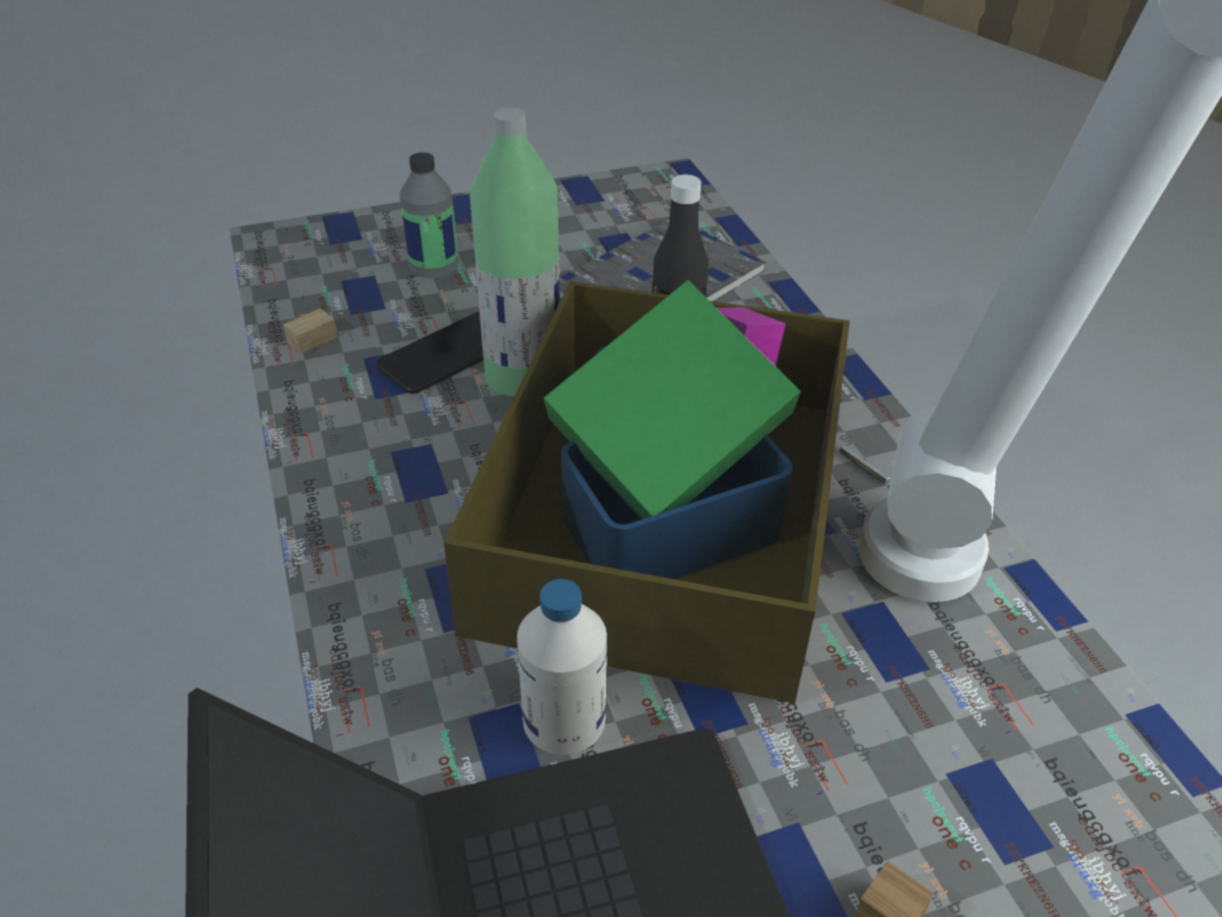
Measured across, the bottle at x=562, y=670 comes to 64 mm.
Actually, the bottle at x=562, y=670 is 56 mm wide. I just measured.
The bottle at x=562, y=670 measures 56 mm across.
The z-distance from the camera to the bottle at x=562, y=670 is 684 mm.
